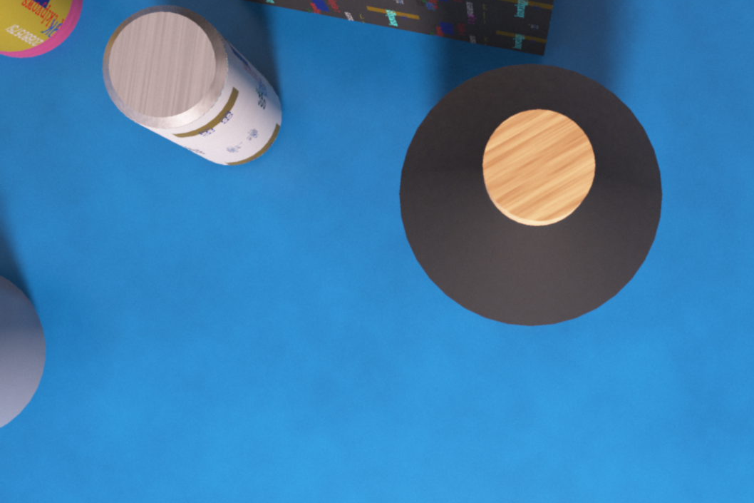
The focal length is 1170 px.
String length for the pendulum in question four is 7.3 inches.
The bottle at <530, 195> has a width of 3.4 inches.
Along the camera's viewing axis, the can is 19.4 inches out.
